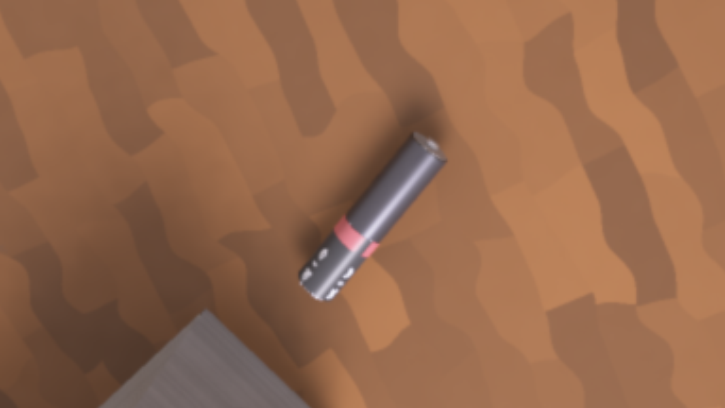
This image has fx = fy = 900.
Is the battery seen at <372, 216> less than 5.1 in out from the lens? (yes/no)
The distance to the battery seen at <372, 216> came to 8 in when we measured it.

No.

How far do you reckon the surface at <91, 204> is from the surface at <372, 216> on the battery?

2.8 in.

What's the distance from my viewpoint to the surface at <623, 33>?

7.7 in.

